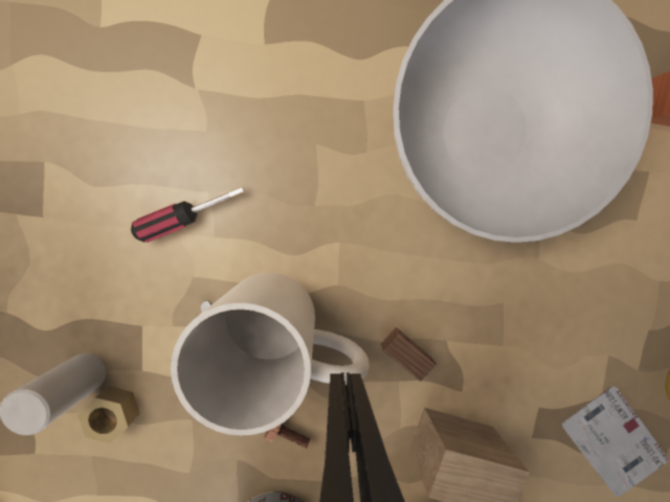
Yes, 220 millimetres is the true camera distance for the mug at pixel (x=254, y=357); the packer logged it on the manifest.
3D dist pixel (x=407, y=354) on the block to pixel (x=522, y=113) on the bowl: 166 millimetres
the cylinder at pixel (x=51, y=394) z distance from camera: 179 millimetres
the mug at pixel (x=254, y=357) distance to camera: 220 millimetres
